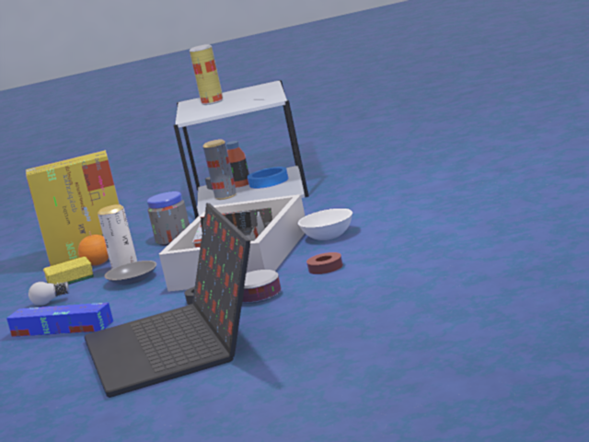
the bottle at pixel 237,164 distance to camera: 3.05 m
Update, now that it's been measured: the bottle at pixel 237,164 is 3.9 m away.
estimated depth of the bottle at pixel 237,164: 3.9 m
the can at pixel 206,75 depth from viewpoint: 3.77 m
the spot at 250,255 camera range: 2.99 m
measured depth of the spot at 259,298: 2.85 m
